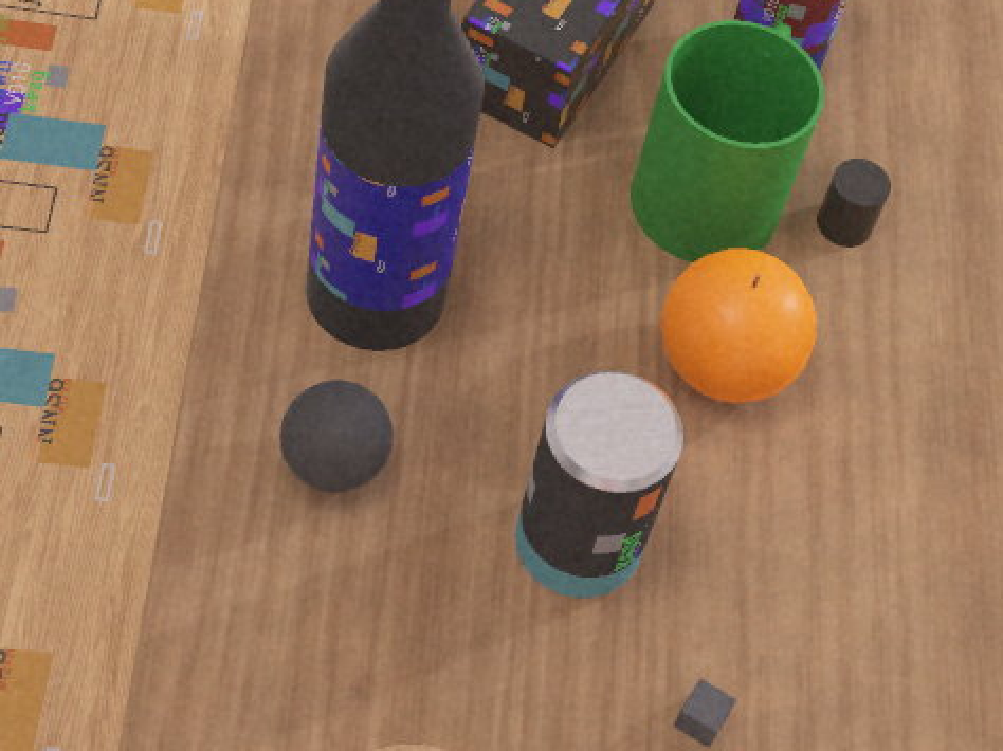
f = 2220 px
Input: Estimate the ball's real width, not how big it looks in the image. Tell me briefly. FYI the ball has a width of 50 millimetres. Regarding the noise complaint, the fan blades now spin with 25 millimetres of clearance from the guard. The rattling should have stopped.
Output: The ball has a width of 50 millimetres.
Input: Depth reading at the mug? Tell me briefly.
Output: Measured from the camera, the mug is 1078 millimetres away.
